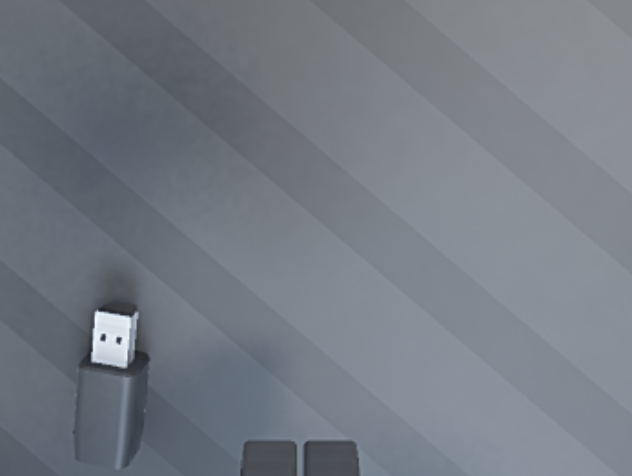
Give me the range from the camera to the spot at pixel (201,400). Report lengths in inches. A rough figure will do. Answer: 7 inches or so.
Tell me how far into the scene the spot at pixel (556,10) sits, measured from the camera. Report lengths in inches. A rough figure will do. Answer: I'd estimate 5 inches.
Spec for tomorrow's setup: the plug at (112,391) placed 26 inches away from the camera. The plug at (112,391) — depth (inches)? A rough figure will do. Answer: Somewhere near 6 inches.
